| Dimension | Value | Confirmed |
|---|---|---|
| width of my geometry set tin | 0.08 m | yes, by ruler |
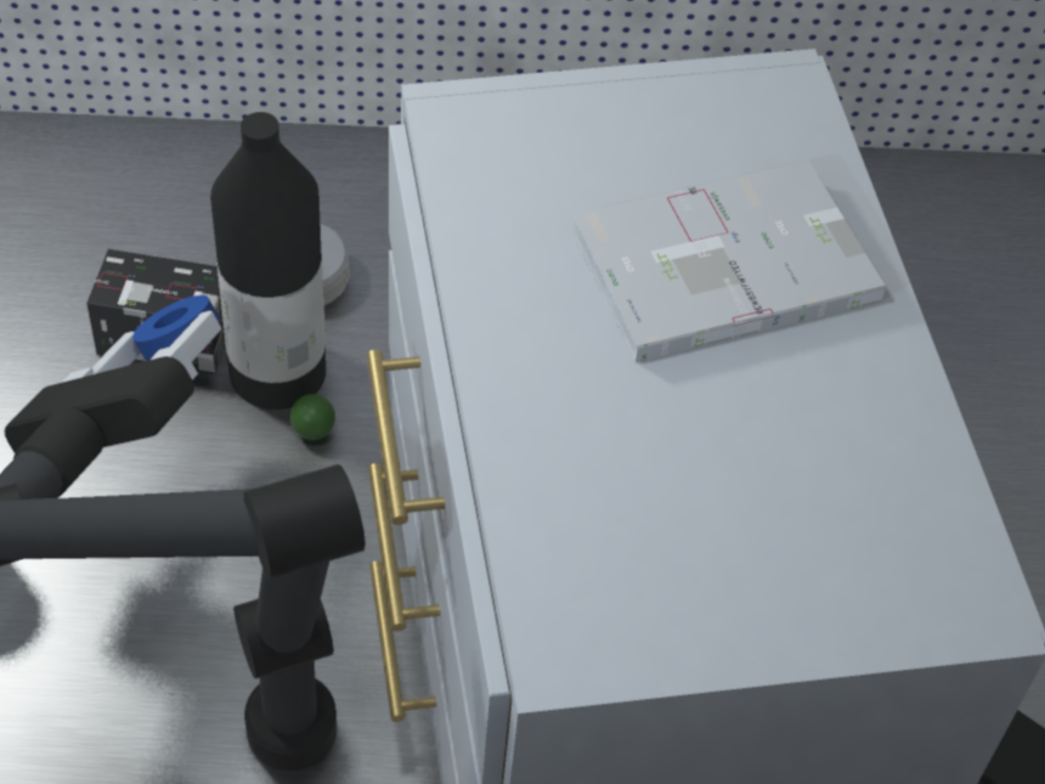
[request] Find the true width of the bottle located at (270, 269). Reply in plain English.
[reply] The span of the bottle located at (270, 269) from edge to edge is 0.08 m.
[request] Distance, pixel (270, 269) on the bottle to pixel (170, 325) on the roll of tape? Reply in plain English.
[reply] In the real scene, pixel (270, 269) on the bottle and pixel (170, 325) on the roll of tape are separated by 0.09 m, point to point.
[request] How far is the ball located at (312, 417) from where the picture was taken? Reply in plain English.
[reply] Along the camera's viewing axis, the ball located at (312, 417) is 1.65 m out.
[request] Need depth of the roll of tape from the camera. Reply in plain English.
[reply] The camera is separated from the roll of tape by 1.54 m.
